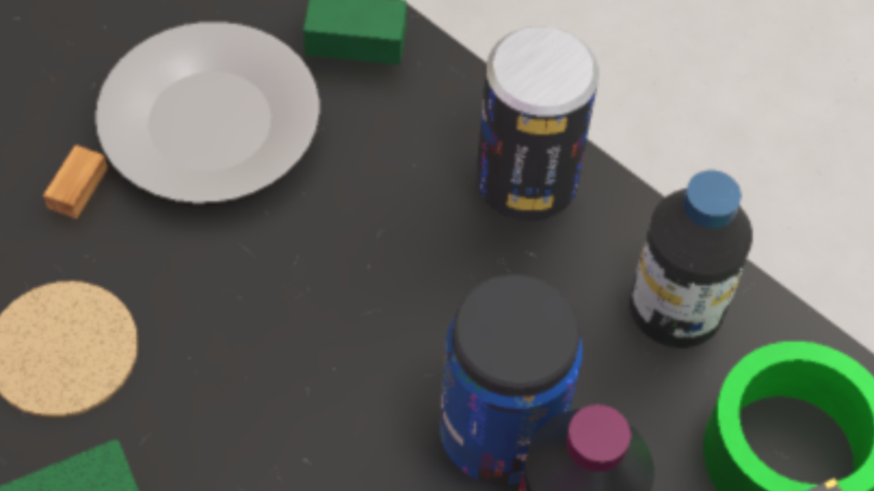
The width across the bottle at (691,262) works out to 57 mm.
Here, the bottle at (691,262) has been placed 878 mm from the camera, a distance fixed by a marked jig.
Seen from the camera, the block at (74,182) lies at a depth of 992 mm.
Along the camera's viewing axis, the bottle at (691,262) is 878 mm out.
